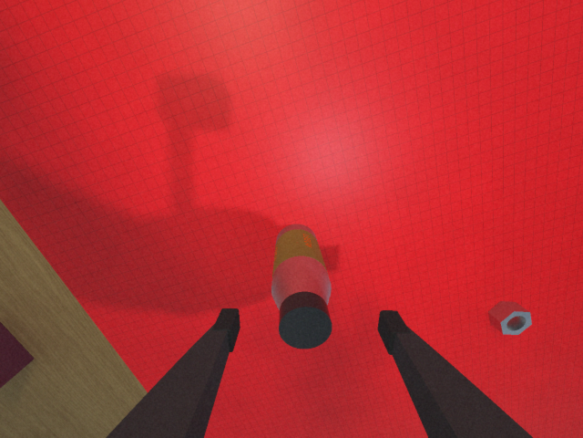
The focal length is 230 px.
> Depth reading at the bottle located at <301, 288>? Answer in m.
0.137 m
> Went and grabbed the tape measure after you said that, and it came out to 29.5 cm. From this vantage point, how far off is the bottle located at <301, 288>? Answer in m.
0.295 m
